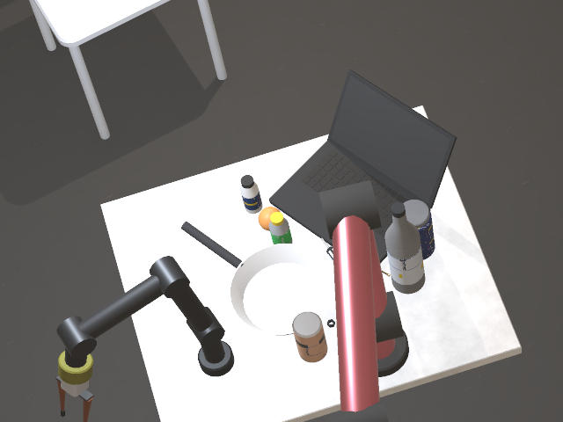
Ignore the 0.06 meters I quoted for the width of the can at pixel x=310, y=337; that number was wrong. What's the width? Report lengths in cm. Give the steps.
Depth ≈ 429.0 cm
Opposite edges: (295, 340), (323, 333)
Span in pixels = √((323 − 295)² + (340 − 333)²) = 29 px
Focal length ≈ 1960 px
True span = depth × span in pixels ÷ focal length = 429.0 × 29 ÷ 1960 = 6.3 cm
